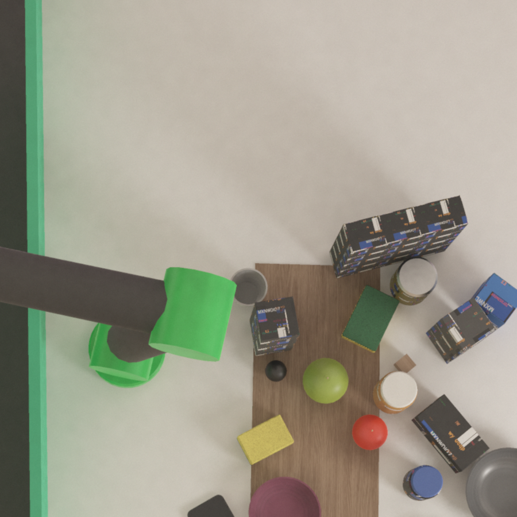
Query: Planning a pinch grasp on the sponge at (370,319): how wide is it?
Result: 0.07 meters
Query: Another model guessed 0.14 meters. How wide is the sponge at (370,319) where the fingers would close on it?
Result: 0.07 meters
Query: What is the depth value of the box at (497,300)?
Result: 3.11 meters
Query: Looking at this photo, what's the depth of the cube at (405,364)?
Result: 3.18 meters
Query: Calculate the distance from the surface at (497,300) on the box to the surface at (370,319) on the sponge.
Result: 0.24 meters
